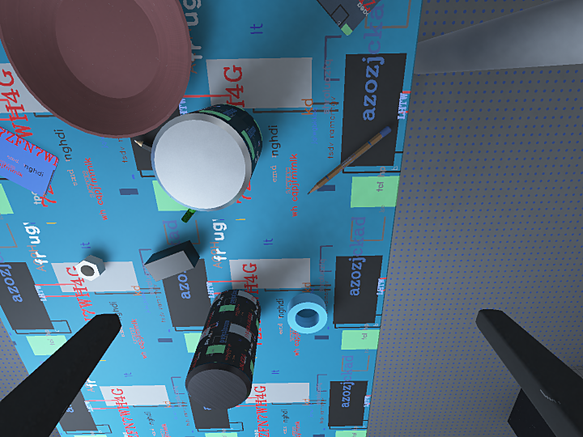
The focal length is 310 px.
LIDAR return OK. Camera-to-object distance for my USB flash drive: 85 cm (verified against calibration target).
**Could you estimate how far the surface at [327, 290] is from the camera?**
40.4 cm

